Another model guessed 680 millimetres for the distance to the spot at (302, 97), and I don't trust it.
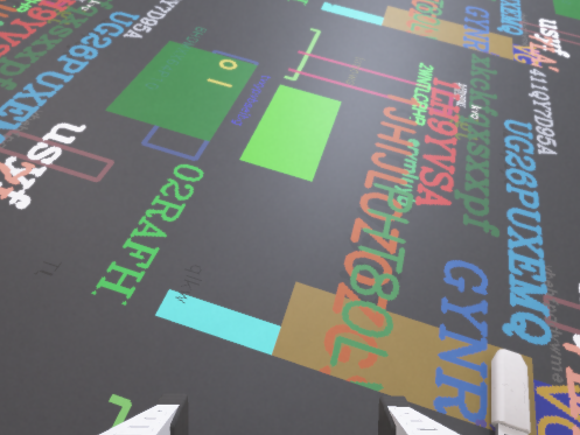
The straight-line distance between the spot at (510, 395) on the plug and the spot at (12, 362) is 240 millimetres.
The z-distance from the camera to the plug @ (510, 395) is 213 millimetres.
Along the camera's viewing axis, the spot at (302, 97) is 354 millimetres out.
